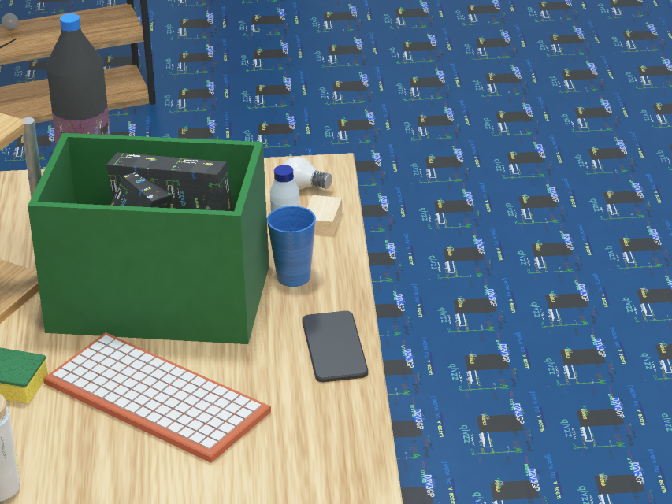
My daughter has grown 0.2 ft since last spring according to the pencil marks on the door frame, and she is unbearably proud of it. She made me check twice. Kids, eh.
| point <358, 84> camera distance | 15 ft |
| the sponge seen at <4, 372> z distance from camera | 8.5 ft |
